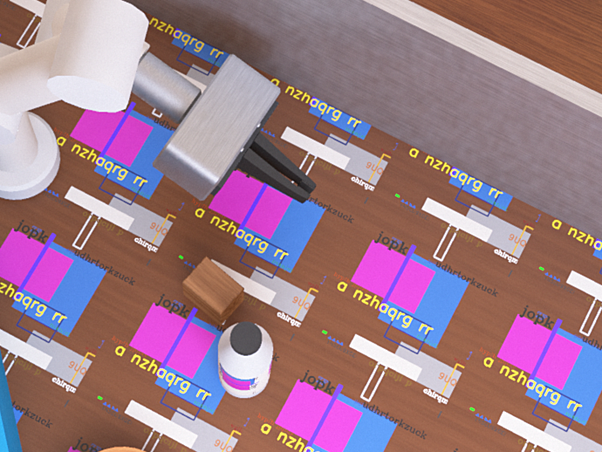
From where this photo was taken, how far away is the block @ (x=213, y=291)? 4.7 ft
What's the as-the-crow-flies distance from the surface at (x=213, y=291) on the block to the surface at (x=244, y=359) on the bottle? 0.4 ft
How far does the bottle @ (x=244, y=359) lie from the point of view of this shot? 4.3 ft
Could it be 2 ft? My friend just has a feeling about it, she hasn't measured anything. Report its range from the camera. 4.3 ft
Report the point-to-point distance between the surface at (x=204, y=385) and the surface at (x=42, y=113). 1.2 ft
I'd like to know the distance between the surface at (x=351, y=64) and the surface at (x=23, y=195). 1.2 ft
